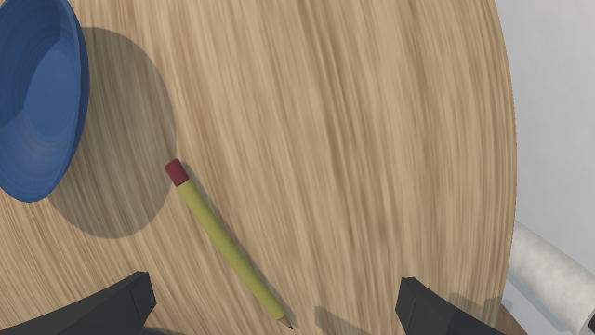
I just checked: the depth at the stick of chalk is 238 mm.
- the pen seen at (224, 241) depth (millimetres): 164
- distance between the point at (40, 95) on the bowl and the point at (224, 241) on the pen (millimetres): 182
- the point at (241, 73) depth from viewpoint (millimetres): 149
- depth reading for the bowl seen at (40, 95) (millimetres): 145
